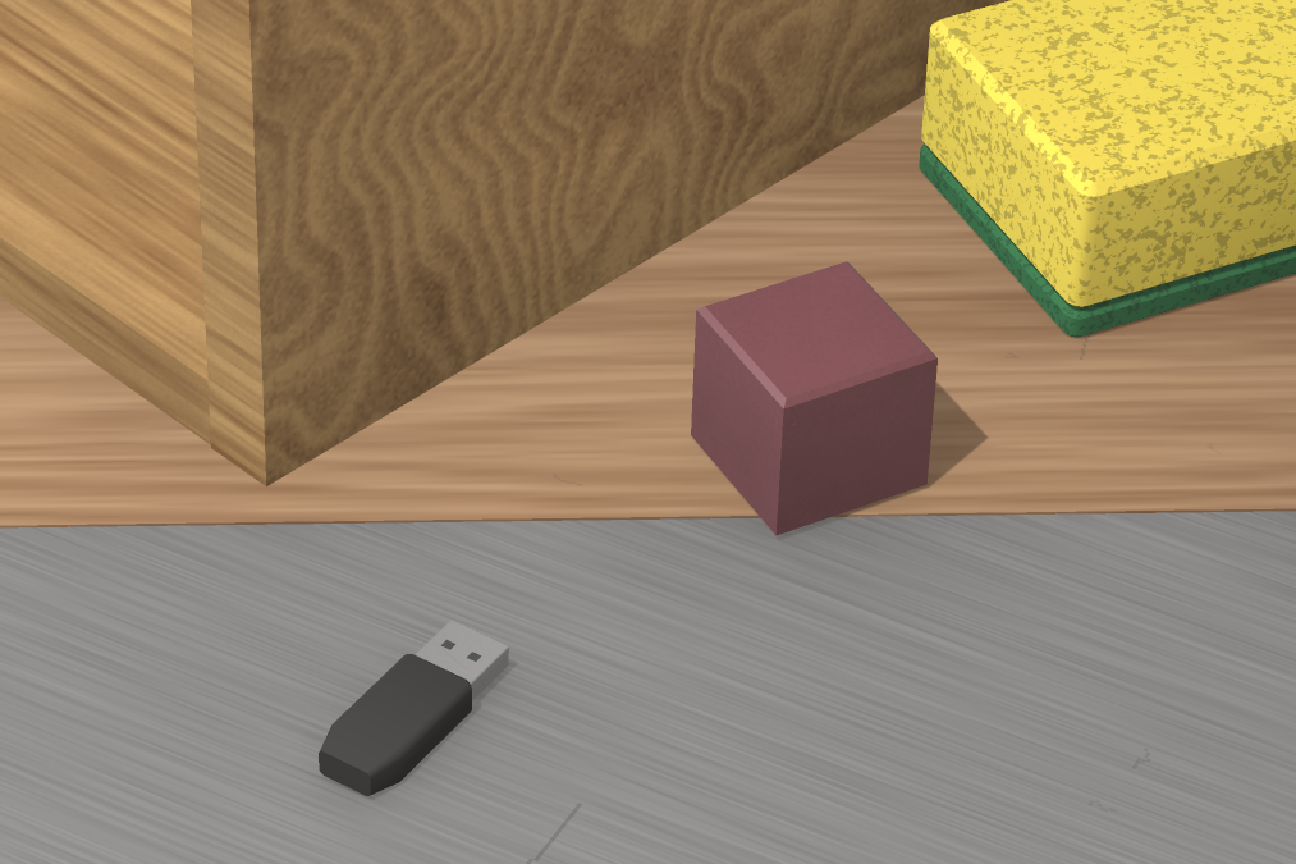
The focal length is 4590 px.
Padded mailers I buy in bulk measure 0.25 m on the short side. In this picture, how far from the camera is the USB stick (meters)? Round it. 0.76 m.
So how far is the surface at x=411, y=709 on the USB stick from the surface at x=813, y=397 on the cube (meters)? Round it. 0.09 m.
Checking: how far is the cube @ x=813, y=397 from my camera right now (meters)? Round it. 0.79 m.
